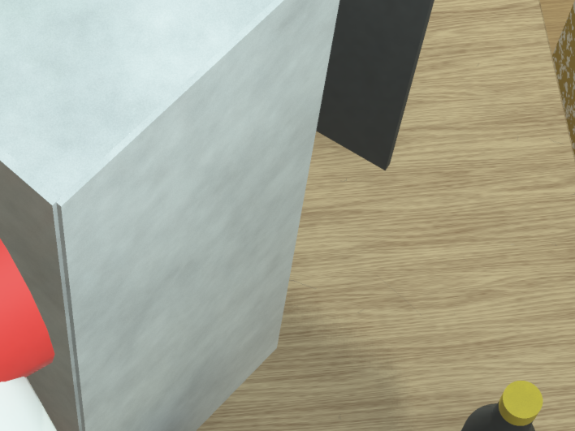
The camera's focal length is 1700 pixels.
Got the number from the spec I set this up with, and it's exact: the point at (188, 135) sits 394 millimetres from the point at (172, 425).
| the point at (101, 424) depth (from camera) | 981 millimetres |
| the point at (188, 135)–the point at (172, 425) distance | 394 millimetres |
